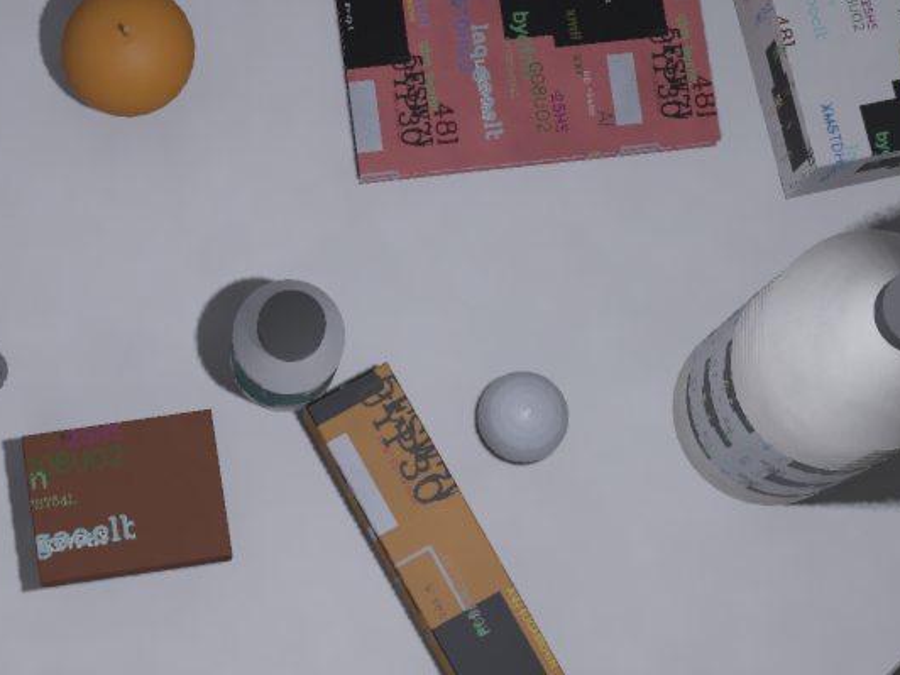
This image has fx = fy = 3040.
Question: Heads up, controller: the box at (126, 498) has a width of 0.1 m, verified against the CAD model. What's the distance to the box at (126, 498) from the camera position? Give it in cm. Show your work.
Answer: Physical span ≈ 10.0 cm (your figure)
Opposite edges: (31, 512), (220, 484)
Span in pixels = √((220 − 31)² + (512 − 484)²) = 191 px
Depth = focal length × physical span / span in pixels = 3040 × 10.0 / 191 = 159.2 cm
